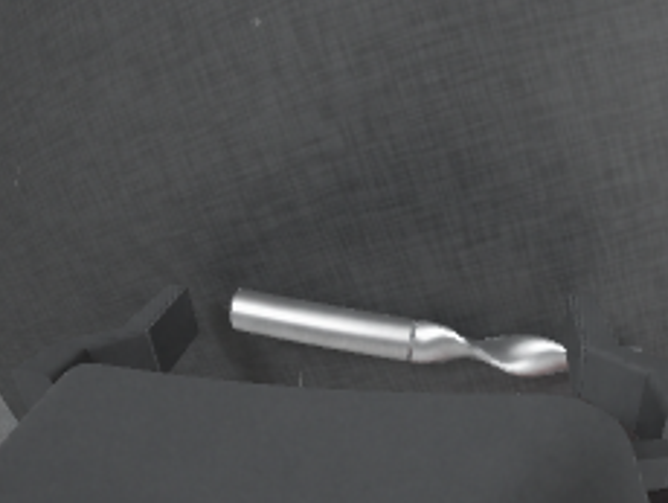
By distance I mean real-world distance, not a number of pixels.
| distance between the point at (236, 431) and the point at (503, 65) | 3.9in |
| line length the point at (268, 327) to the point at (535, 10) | 4.2in |
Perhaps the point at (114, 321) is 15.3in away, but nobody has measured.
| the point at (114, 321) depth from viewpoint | 7.4in |
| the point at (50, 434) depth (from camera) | 3.2in |
